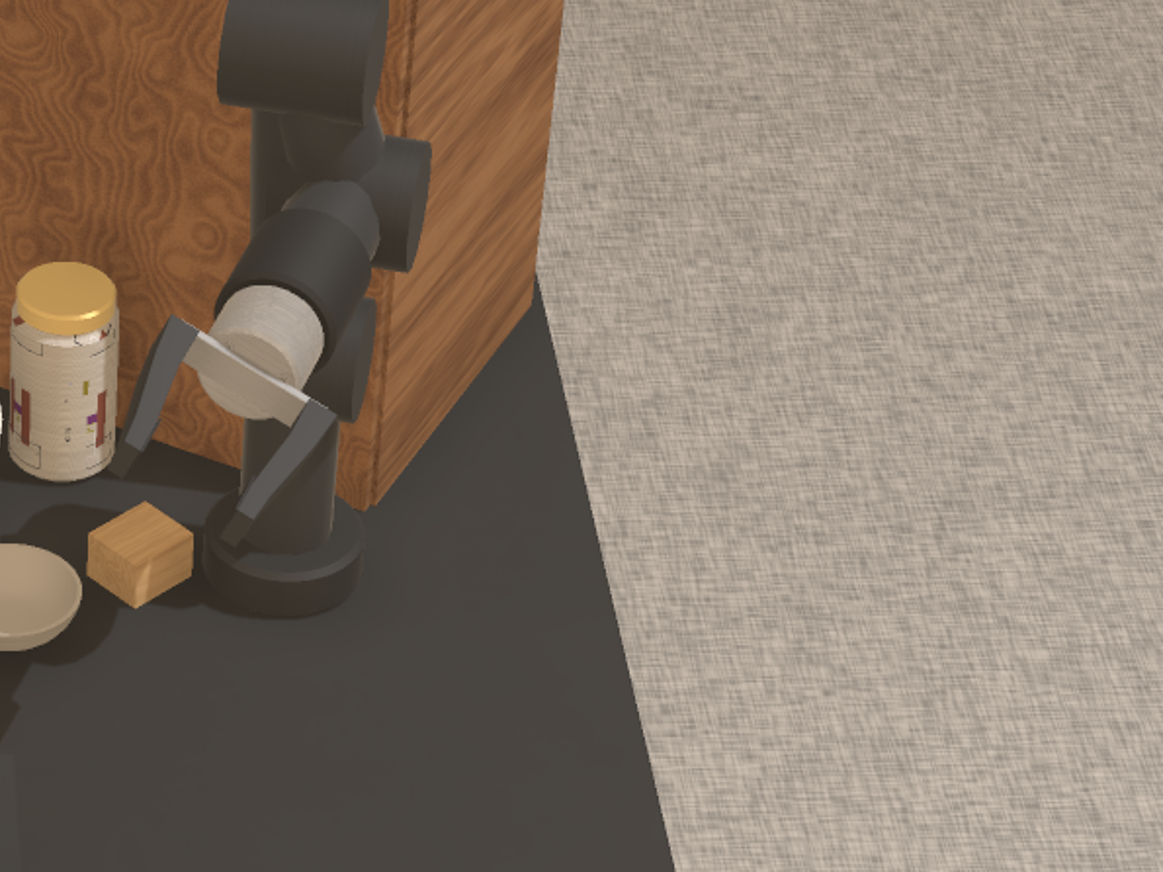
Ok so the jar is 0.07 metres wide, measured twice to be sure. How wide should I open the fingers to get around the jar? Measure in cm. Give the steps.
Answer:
Physical size ≈ 7.0 cm, as given
There's nothing to calculate: the width is 7.0 cm.
